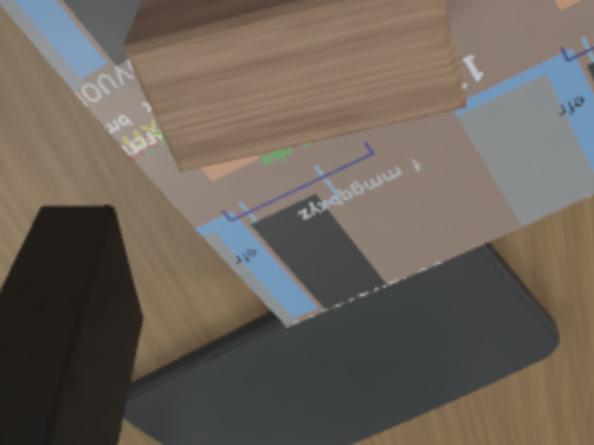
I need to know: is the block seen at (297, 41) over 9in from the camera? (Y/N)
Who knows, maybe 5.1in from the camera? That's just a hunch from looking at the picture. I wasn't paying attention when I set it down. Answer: N.
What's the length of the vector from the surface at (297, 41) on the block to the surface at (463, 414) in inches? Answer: 8.3in.
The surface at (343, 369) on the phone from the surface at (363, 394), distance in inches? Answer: 0.7in.
